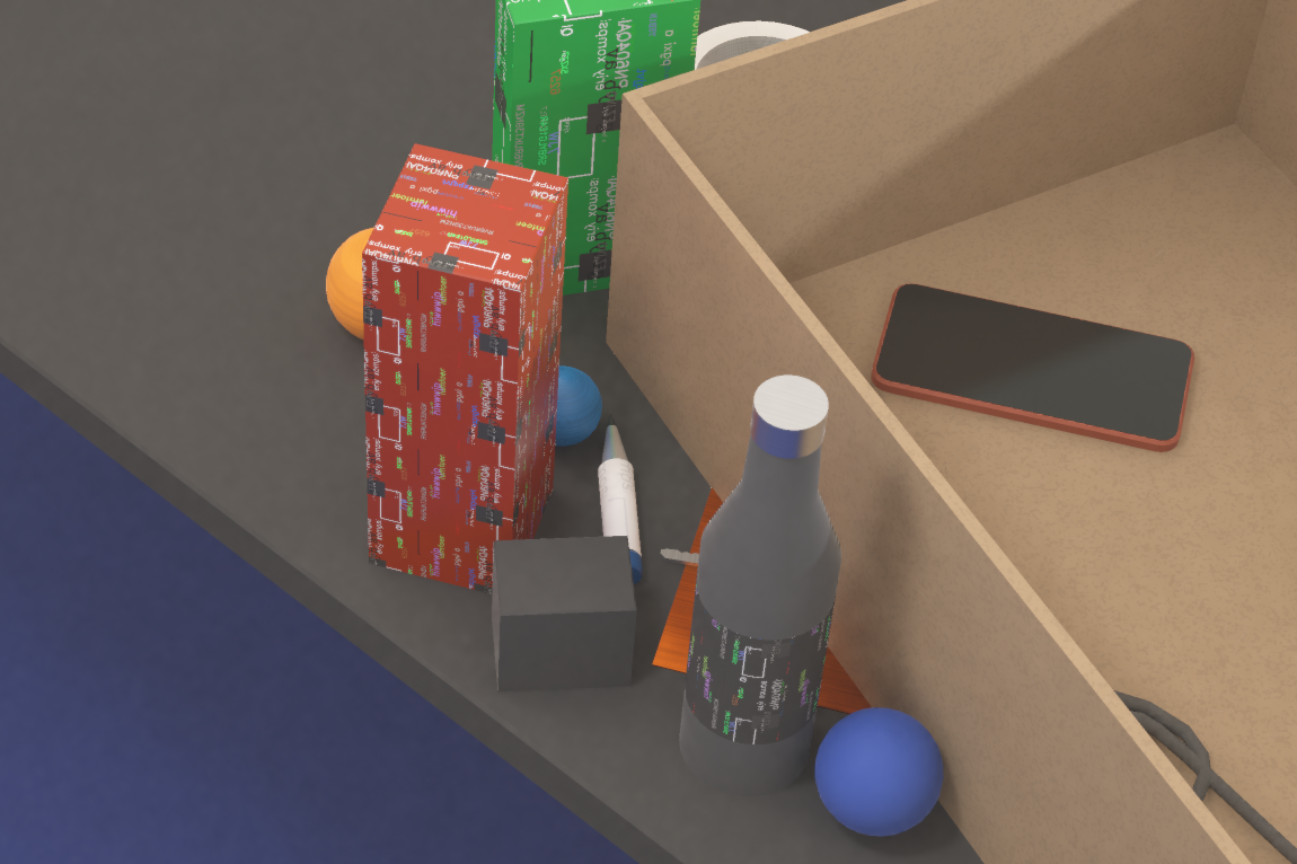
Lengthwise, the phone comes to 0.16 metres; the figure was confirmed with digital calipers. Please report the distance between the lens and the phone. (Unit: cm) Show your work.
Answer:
Actual size ≈ 16.0 cm (from the question)
Opposite edges: (882, 333), (1187, 400)
Size in the image = √((1187 − 882)² + (400 − 333)²) = 312 px
Focal length ≈ 2940 px
Distance = focal length × actual size / size in the image = 2940 × 16.0 / 312 = 150.8 cm
